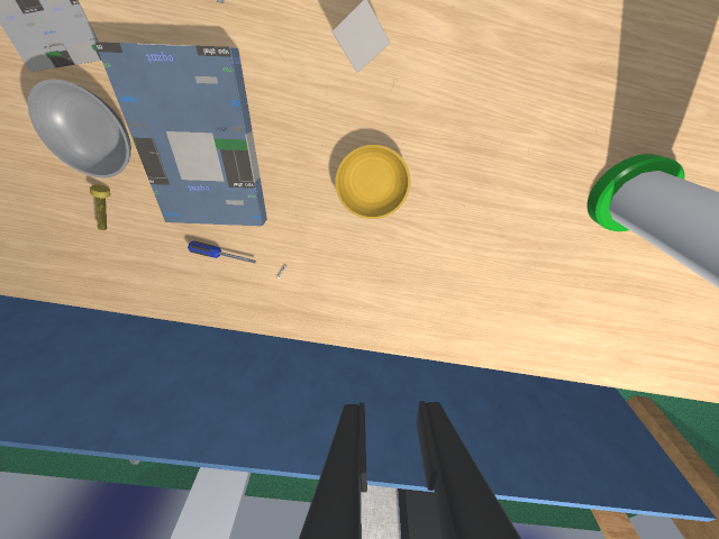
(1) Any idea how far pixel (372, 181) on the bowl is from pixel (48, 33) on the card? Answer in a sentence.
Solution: It comes to 0.344 meters.
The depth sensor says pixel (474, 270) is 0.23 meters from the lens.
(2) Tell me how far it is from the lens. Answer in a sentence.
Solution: It's 0.23 meters away.
